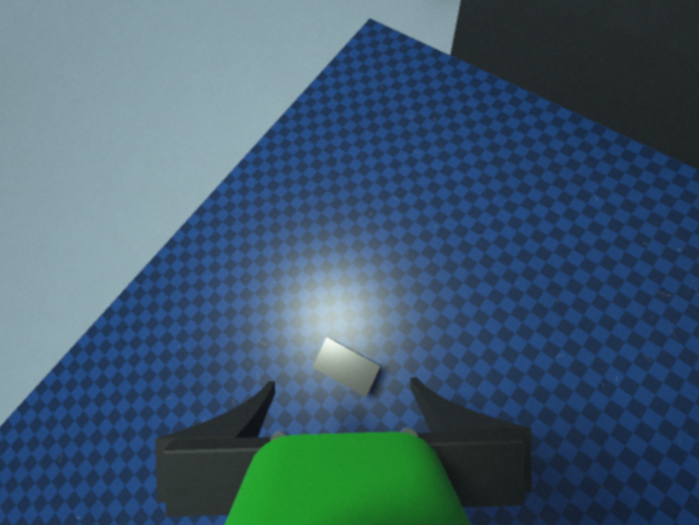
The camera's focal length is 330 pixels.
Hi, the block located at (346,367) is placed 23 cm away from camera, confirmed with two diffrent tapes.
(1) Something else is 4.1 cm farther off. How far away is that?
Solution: 27.1 cm
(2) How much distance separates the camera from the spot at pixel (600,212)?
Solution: Approximately 26 cm
